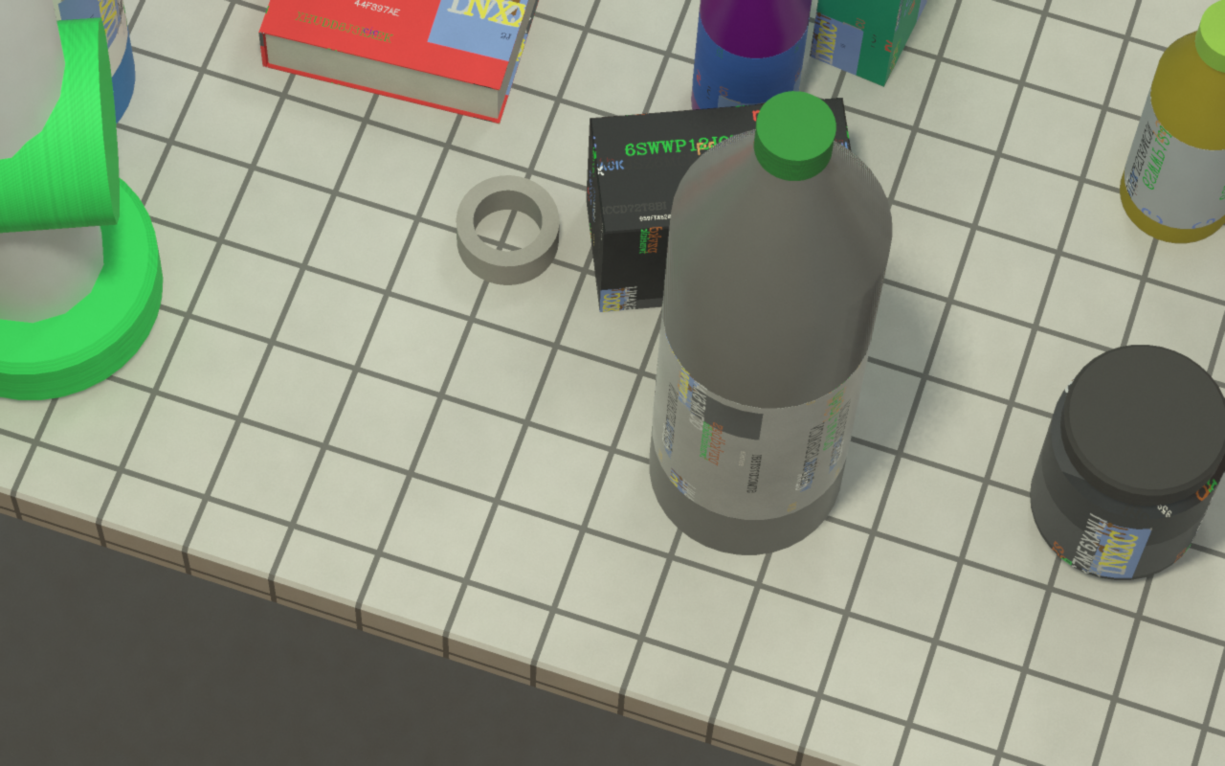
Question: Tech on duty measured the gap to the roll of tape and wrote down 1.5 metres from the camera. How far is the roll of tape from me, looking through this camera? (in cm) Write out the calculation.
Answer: Depth ≈ 150.0 cm (as stated)
So the depth is 150.0 cm.
